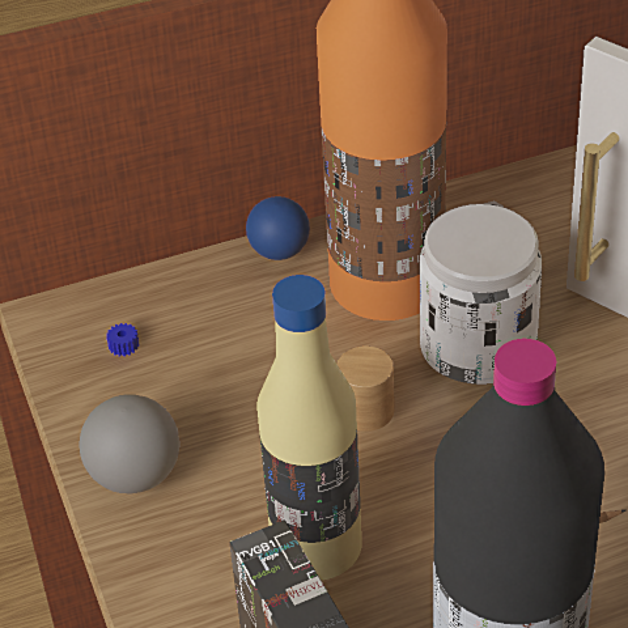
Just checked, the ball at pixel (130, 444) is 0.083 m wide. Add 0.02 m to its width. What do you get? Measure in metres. 0.103
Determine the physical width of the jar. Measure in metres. 0.107
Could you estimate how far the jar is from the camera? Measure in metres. 1.55
